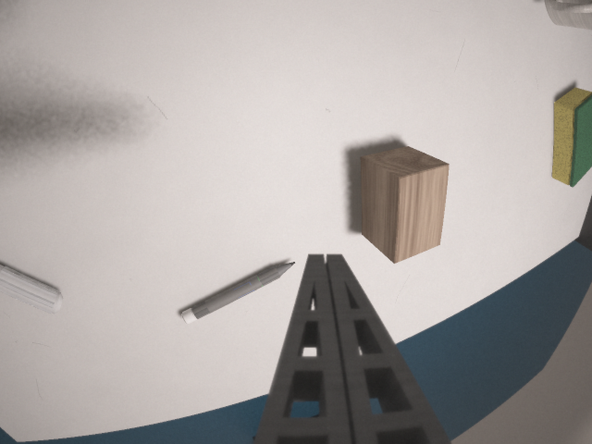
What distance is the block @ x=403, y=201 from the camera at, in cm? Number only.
20.8
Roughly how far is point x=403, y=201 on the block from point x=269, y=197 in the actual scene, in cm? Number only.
8.8
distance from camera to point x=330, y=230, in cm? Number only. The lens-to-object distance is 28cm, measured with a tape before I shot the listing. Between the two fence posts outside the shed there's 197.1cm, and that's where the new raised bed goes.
28
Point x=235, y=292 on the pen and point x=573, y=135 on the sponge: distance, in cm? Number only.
45
